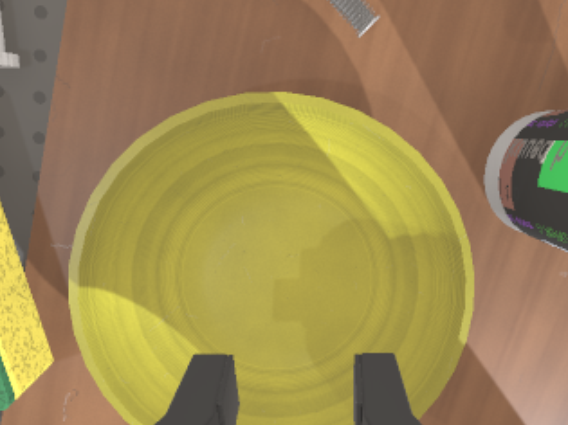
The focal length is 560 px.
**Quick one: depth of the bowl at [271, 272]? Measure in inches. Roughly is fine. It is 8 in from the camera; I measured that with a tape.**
8 in

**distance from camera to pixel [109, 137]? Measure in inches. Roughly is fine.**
about 8 in

